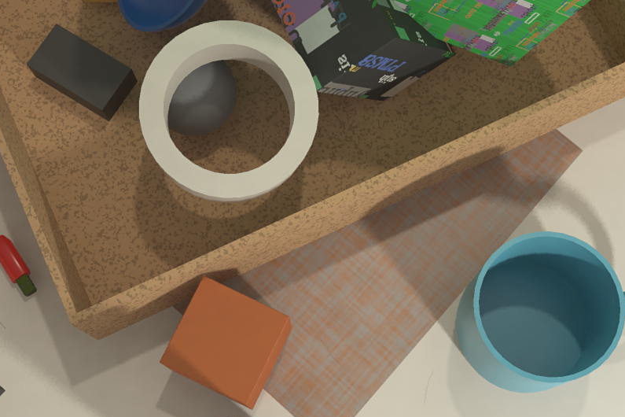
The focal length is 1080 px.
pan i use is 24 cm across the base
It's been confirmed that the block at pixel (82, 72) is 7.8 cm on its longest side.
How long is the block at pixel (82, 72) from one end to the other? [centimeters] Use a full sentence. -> The true length of the block at pixel (82, 72), not its pixel size, is 7.8 cm.
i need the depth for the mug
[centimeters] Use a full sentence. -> The range from the camera to the mug is 83.1 cm.
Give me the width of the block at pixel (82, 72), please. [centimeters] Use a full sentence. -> The block at pixel (82, 72) has a width of 4.4 cm.
